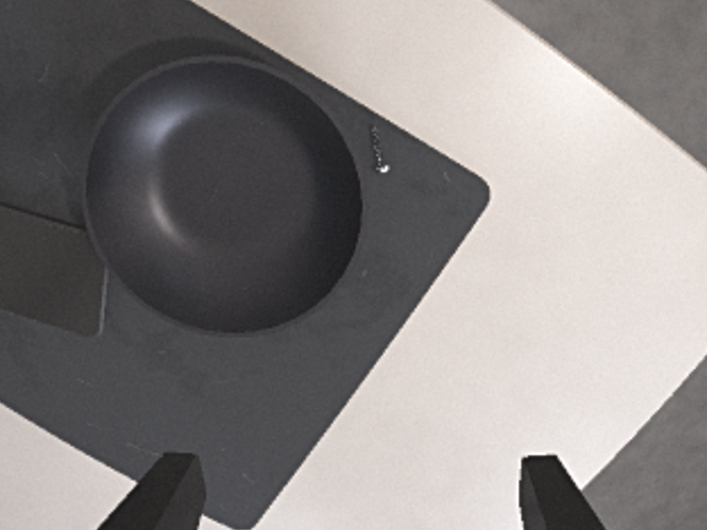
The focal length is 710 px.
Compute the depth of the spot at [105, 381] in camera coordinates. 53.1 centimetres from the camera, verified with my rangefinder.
The stated value is 53.1 centimetres.

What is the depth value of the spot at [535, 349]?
That's 50.8 centimetres.

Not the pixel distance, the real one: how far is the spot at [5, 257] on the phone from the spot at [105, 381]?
12.3 centimetres

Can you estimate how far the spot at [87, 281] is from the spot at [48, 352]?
8.5 centimetres

